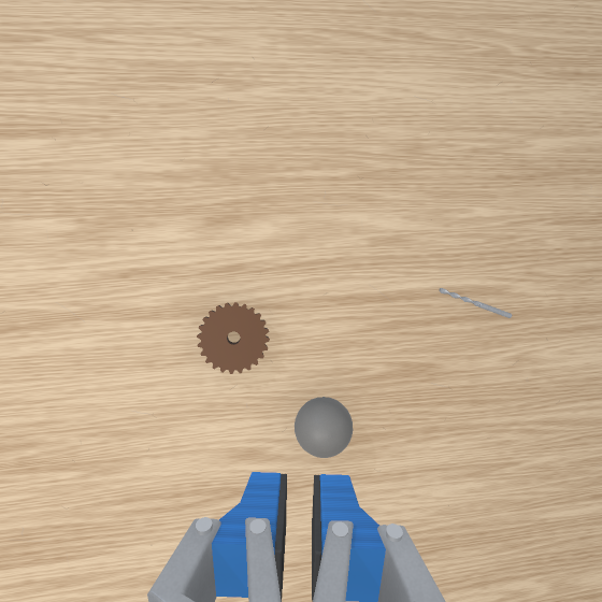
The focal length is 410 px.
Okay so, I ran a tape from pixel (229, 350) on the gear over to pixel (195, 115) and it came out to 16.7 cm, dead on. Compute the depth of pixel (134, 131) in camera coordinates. approximately 28.6 cm
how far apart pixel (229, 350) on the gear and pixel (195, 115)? 16.7 cm
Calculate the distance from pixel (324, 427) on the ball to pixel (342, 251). approximately 12.6 cm
